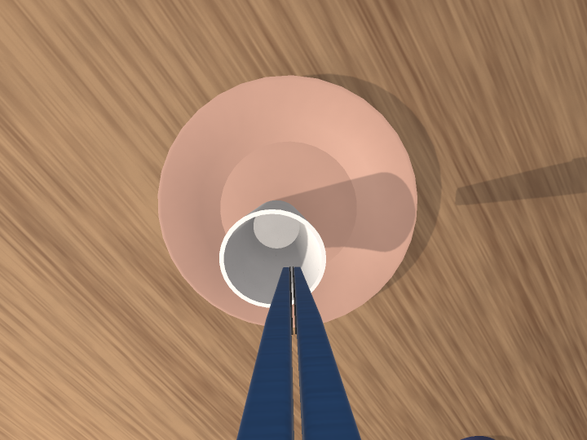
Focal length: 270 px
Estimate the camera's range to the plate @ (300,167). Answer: 24.6 cm
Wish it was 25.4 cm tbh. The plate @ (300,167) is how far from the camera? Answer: 24.6 cm
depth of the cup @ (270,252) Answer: 25.4 cm
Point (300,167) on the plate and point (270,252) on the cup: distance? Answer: 8.4 cm
